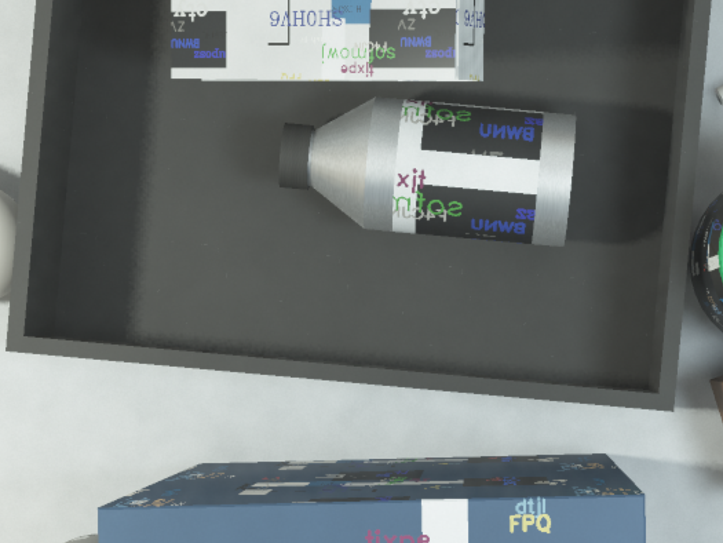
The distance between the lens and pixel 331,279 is 111.4 cm.
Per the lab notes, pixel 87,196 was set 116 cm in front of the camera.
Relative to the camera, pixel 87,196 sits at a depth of 116 cm.
